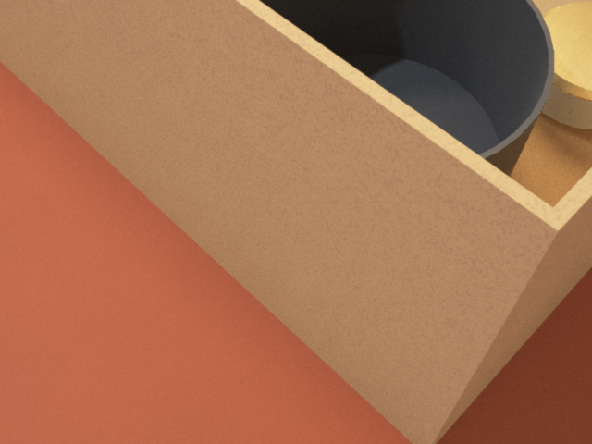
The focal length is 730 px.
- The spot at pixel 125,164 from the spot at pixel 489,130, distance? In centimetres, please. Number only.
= 22.5
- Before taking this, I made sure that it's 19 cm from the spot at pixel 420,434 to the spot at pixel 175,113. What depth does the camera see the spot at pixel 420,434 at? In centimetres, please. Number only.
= 34.9
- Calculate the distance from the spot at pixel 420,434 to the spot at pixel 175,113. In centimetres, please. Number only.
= 19
